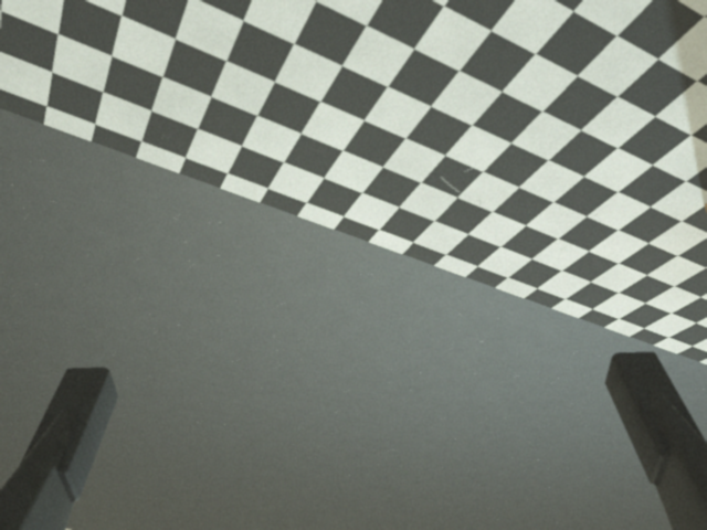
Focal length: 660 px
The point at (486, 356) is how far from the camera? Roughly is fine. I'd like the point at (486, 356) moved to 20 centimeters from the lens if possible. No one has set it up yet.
185 centimeters
